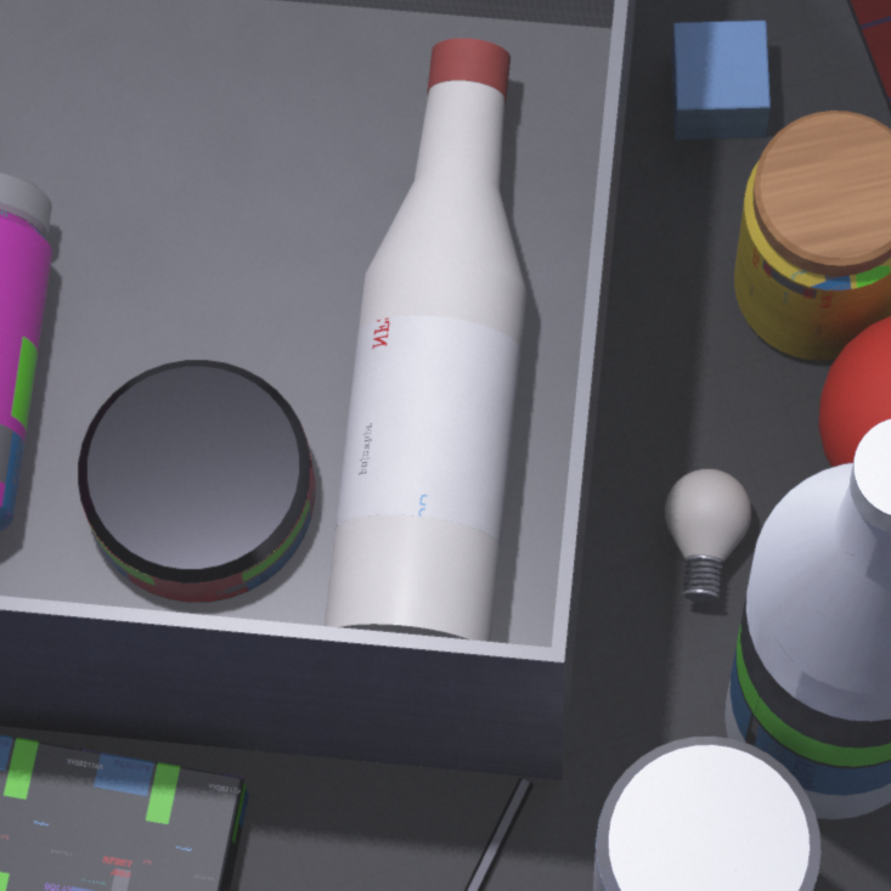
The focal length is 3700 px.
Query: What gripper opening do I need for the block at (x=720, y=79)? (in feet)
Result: 0.1 ft
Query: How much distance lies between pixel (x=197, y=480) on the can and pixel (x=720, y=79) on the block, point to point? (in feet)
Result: 0.8 ft
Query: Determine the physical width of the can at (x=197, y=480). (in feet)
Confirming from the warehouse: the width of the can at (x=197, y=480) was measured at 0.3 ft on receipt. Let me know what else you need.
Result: 0.3 ft
